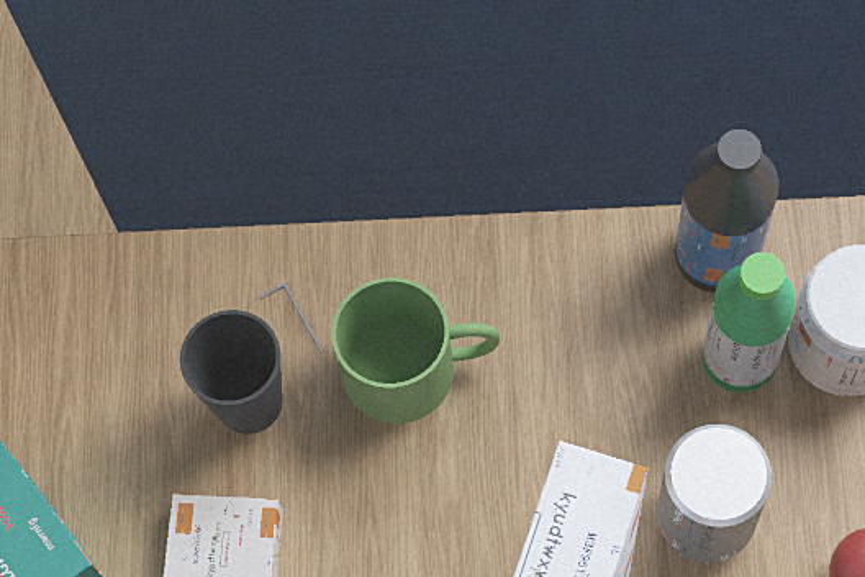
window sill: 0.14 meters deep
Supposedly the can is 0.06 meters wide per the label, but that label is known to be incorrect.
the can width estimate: 0.07 meters.
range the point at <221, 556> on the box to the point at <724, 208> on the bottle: 0.44 meters.
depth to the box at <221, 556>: 1.49 meters.
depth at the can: 1.42 meters.
